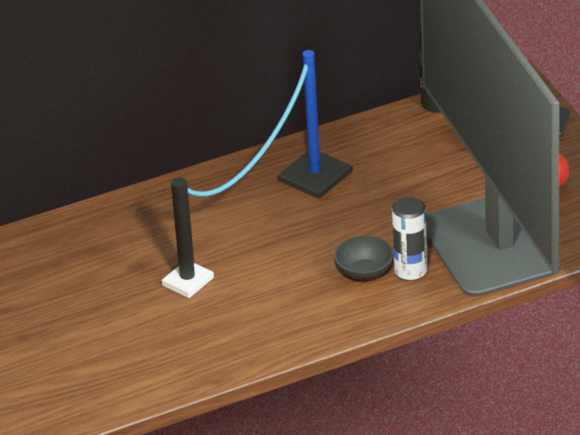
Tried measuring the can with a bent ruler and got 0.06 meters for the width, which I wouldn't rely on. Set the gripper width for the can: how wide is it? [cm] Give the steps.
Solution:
Depth ≈ 518.4 cm
Opposite edges: (393, 239), (426, 238)
Size in pixels = √((426 − 393)² + (239 − 238)²) = 33 px
Focal length ≈ 3280 px
Actual size = depth × size in pixels ÷ focal length = 518.4 × 33 ÷ 3280 = 5.2 cm
